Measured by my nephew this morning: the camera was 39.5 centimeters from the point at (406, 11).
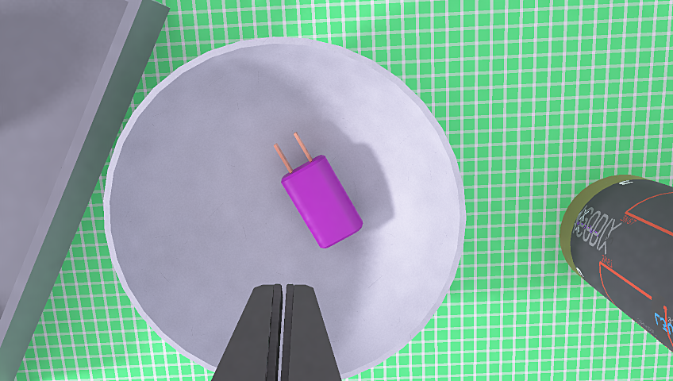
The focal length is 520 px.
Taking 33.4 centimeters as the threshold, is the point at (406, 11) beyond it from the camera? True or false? True
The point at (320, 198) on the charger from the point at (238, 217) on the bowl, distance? 7.6 centimeters
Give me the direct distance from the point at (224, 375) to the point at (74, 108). 33.8 centimeters
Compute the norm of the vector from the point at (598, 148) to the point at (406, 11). 18.7 centimeters
